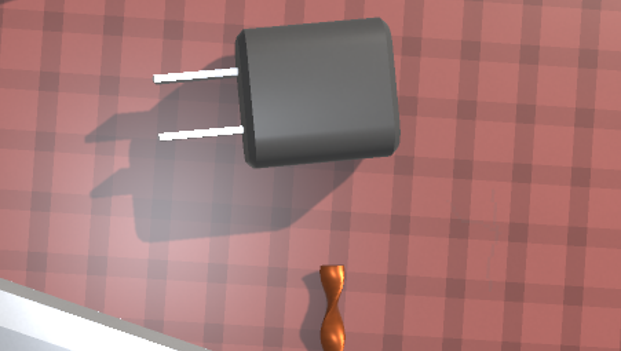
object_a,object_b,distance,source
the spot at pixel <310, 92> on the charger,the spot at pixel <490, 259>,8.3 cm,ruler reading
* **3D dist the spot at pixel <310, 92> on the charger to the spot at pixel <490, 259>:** 8.3 cm
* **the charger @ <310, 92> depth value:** 23.3 cm
